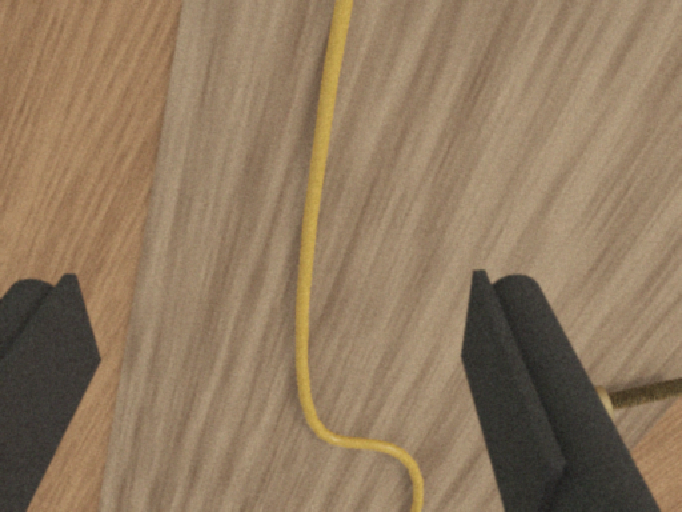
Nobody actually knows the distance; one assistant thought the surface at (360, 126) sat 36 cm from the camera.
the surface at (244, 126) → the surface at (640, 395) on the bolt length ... 19.5 cm
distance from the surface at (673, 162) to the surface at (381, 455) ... 17.7 cm
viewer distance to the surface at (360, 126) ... 18.8 cm
